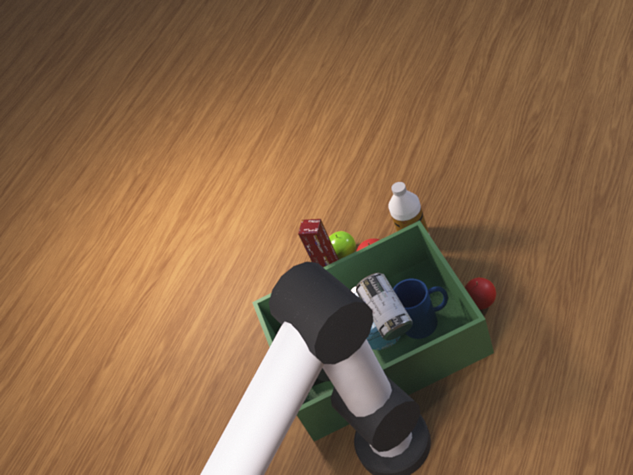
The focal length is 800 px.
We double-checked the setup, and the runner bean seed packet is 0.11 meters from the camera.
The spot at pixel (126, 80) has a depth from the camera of 2.69 meters.
